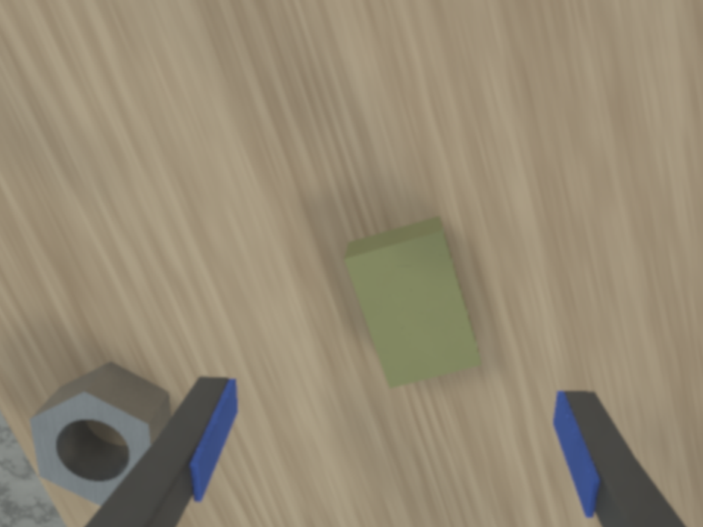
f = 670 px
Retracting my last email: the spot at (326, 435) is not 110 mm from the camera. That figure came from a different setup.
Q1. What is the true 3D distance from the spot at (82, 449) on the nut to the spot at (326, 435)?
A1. About 84 mm.

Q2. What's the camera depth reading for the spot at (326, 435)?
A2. About 240 mm.

